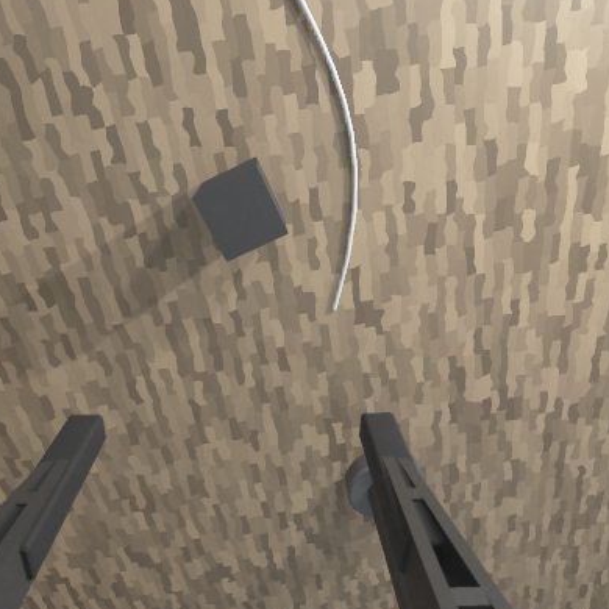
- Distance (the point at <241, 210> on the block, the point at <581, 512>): 0.59 m
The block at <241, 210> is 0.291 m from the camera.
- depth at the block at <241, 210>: 0.291 m
